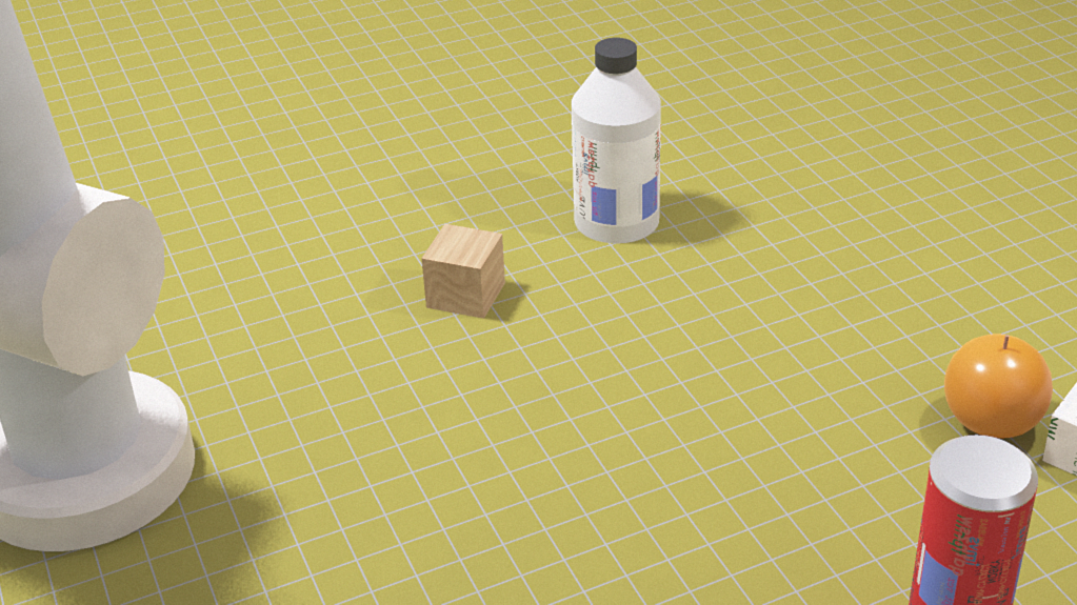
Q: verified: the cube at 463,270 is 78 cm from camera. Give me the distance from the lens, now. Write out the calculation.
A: Depth ≈ 78.0 cm (given)
No estimate is needed, so the answer is 78.0 cm.
